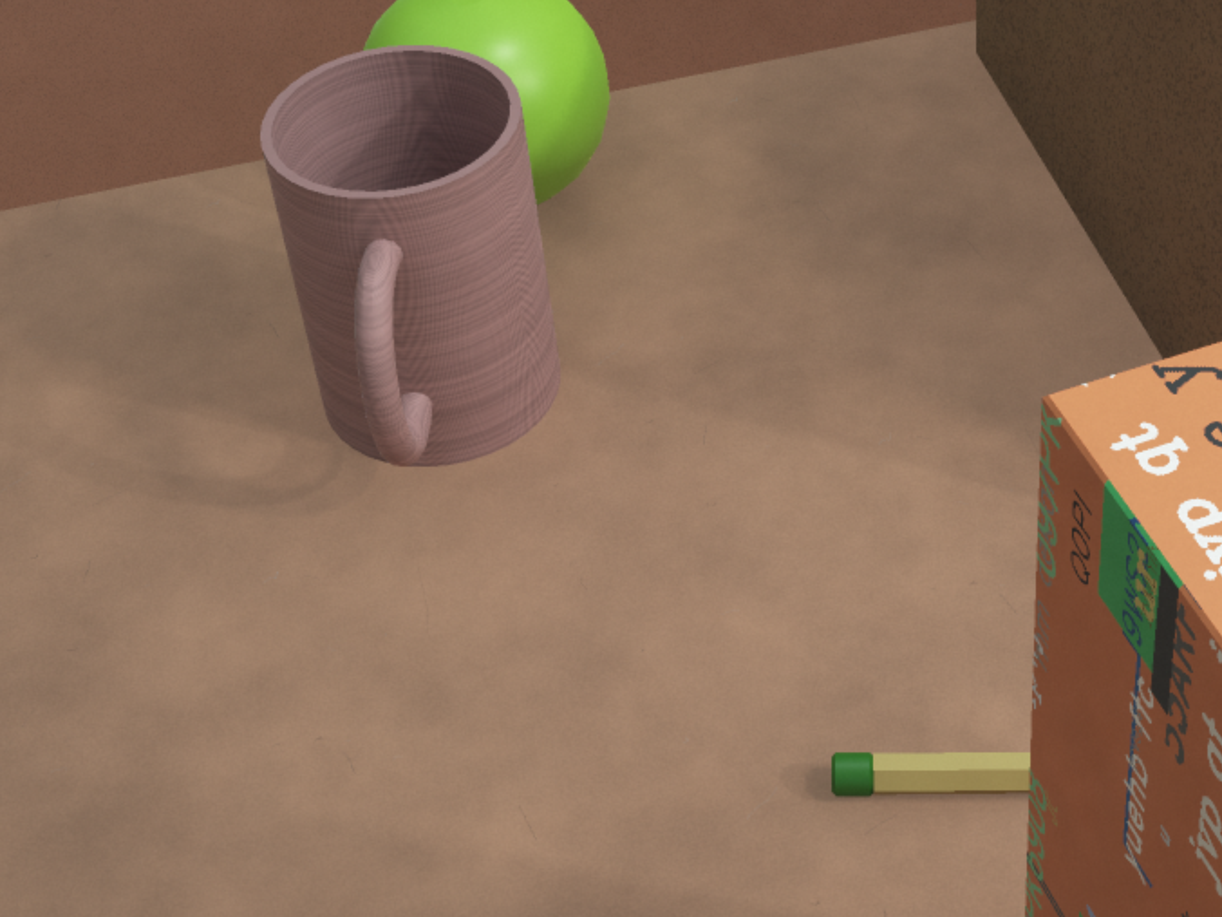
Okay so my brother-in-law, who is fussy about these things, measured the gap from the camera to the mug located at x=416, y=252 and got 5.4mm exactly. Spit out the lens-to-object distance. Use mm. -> 5.4mm can't be right. It looks like about 637mm.
